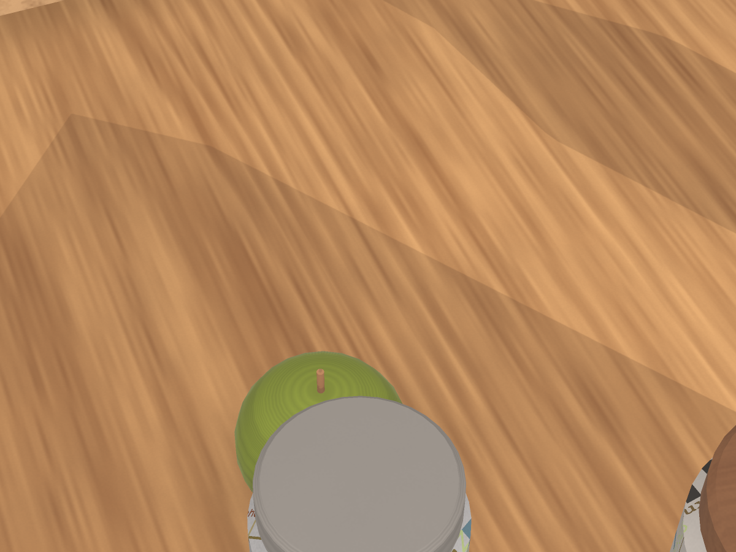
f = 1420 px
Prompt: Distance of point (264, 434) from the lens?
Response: 47.1 cm

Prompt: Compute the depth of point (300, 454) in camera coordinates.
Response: 38.5 cm

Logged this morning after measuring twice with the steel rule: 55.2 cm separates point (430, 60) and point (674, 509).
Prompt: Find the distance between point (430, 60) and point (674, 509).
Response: 55.2 cm

